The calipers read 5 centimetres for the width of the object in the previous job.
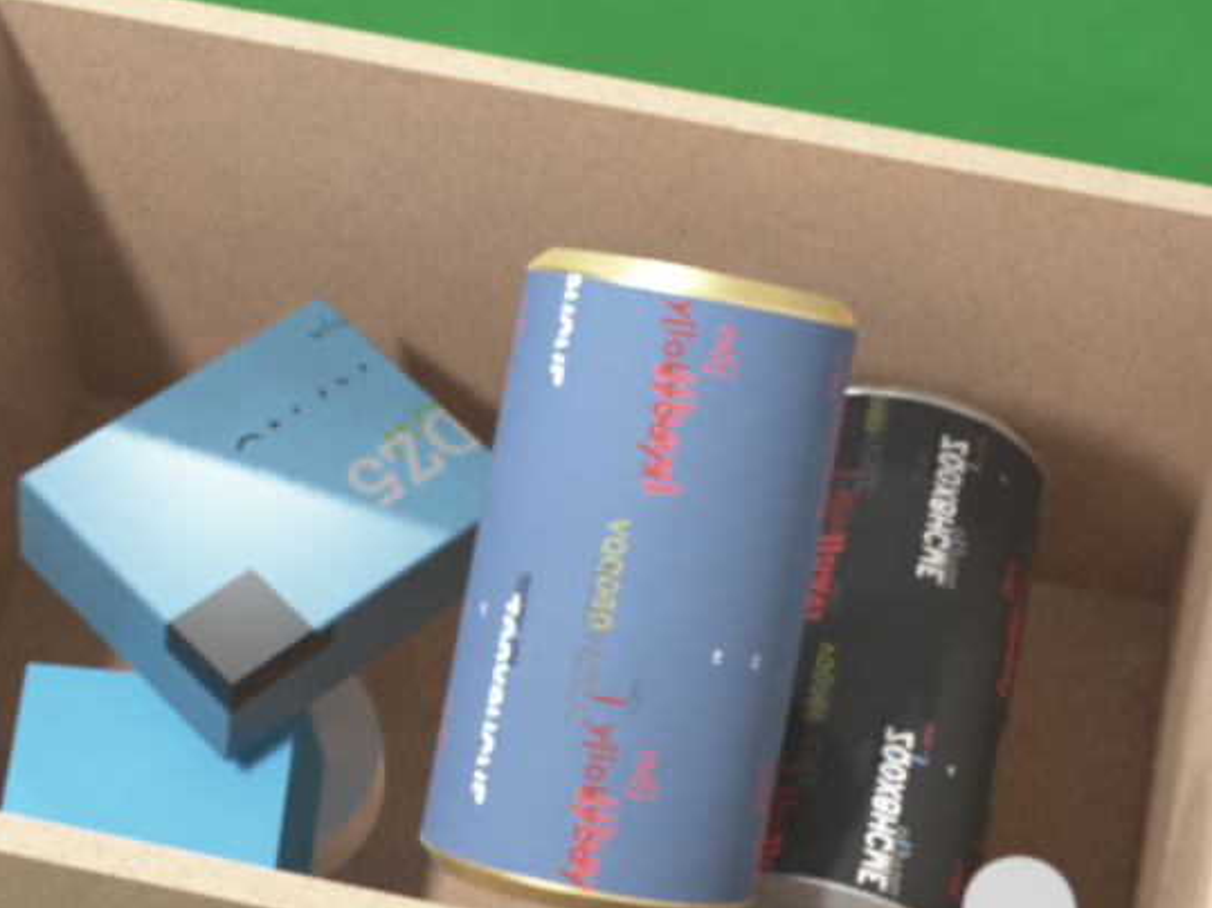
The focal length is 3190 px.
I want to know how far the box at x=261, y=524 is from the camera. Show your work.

Real span ~ 9.0 cm
Opposite edges: (102, 635), (436, 402)
Span in the image = sqrt((436 - 102)**2 + (635 - 402)**2) = 407 px
Depth = focal length * real span / span in the image = 3190 * 9.0 / 407 = 70.5 cm
